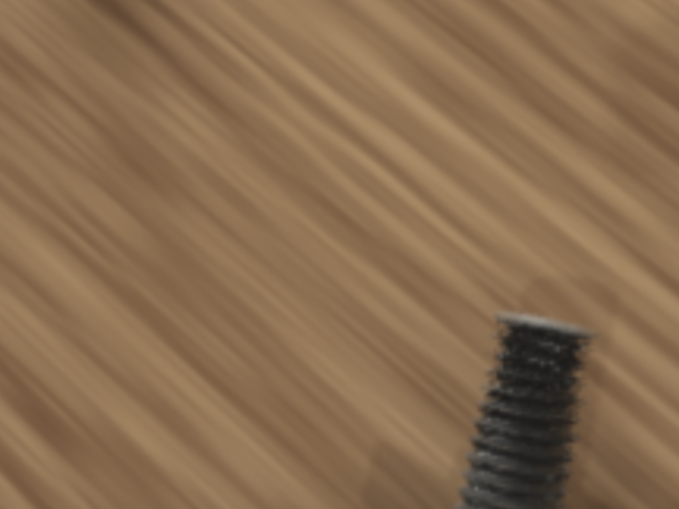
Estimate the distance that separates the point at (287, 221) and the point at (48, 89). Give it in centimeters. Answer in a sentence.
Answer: The straight-line distance between the point at (287, 221) and the point at (48, 89) is 6.8 cm.
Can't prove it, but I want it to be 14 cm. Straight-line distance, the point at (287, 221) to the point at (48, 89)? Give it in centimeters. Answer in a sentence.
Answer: The straight-line distance between the point at (287, 221) and the point at (48, 89) is 6.8 cm.
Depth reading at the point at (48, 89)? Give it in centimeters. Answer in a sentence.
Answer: The point at (48, 89) sits 17.2 cm from the camera.
